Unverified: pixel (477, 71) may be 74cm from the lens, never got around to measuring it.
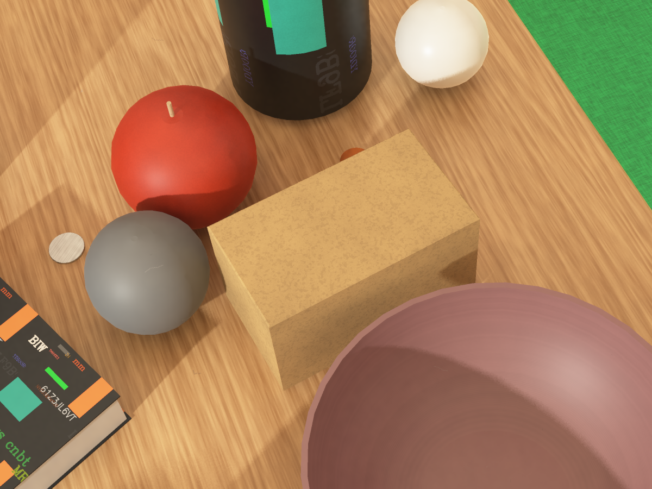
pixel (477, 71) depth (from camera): 72.3cm
